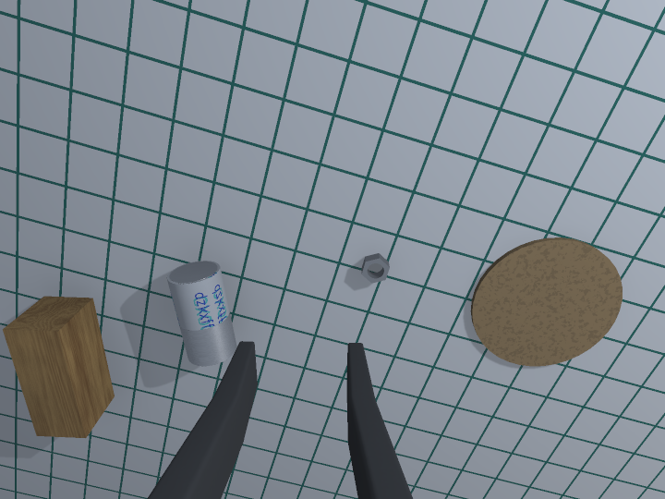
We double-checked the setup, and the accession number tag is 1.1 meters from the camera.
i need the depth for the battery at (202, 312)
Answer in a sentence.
The range from the camera to the battery at (202, 312) is 0.279 meters.
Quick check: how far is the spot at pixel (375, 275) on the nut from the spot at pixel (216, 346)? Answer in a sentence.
The segment joining the spot at pixel (375, 275) on the nut and the spot at pixel (216, 346) has a length of 0.112 meters.
